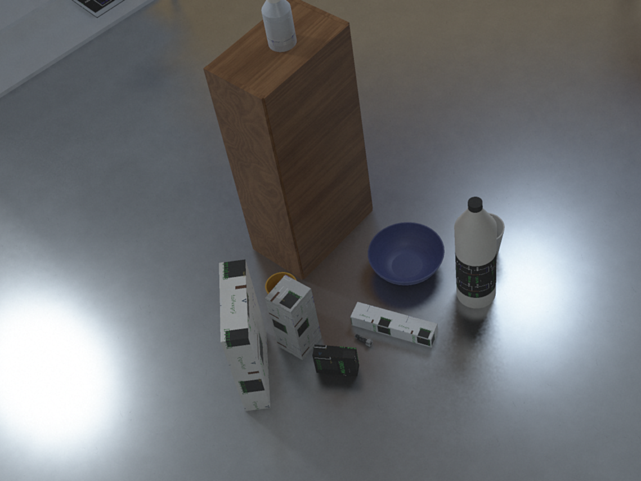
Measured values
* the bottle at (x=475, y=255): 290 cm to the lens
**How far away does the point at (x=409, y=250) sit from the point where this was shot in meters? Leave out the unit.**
3.25

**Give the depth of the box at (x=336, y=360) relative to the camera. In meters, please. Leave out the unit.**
2.95

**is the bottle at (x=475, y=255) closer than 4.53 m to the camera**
yes

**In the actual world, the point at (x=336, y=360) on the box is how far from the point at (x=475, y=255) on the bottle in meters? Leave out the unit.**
0.48

